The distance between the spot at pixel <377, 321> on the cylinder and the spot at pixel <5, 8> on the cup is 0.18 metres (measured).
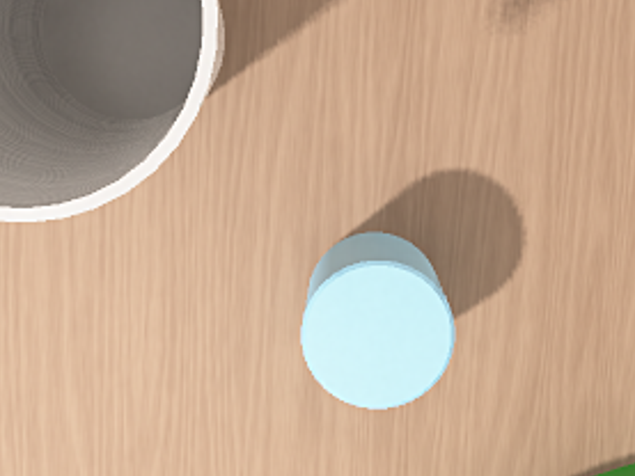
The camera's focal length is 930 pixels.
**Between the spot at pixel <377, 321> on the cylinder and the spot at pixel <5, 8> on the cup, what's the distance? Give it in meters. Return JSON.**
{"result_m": 0.18}

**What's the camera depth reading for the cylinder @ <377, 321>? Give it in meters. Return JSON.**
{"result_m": 0.344}

